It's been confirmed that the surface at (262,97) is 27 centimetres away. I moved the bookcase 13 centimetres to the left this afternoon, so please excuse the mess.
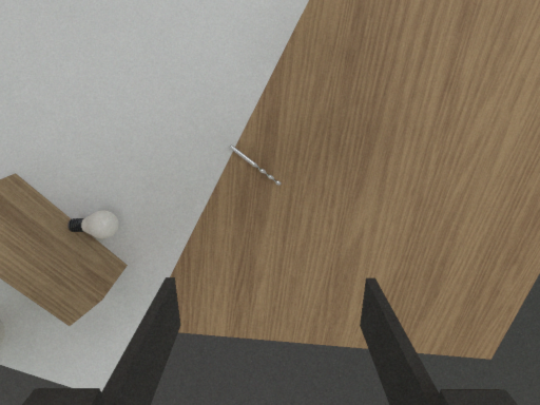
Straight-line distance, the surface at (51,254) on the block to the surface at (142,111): 15 centimetres.
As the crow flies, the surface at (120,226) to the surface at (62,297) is 8 centimetres.
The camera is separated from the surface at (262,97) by 27 centimetres.
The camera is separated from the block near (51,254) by 27 centimetres.
